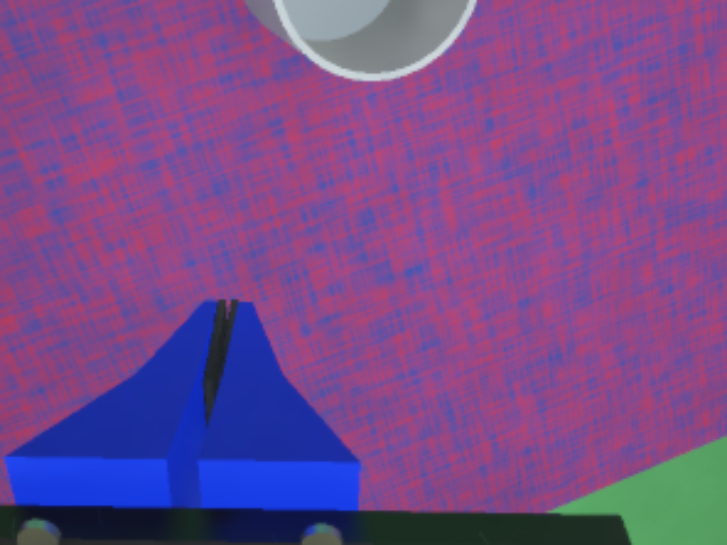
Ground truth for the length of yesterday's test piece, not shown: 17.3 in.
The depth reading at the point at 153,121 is 15.6 in.
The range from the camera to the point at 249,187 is 16.7 in.
